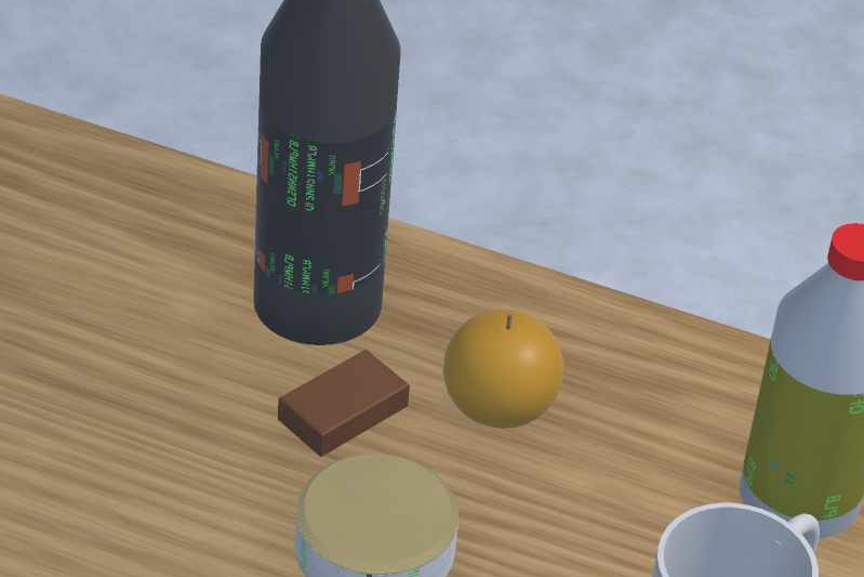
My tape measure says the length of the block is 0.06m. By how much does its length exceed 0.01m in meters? 0.05m
